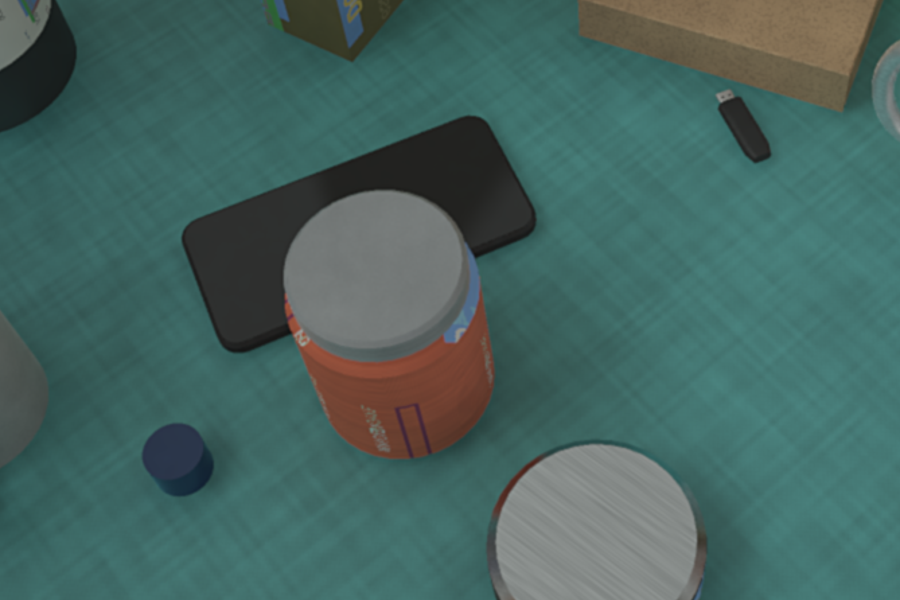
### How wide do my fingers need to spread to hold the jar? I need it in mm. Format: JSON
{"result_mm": 71}

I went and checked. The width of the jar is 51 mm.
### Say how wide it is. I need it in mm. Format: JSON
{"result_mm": 51}

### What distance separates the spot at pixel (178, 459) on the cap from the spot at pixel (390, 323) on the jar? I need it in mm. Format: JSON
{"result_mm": 93}

